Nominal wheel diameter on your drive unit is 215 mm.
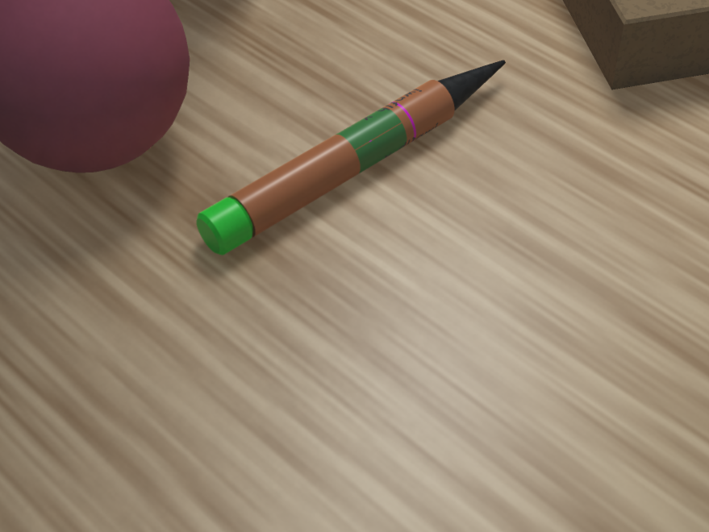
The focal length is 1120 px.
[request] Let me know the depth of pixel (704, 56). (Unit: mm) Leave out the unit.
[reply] 314
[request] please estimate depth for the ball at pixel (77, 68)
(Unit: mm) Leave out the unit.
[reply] 261
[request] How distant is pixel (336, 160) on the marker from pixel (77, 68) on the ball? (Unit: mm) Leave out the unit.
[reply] 68
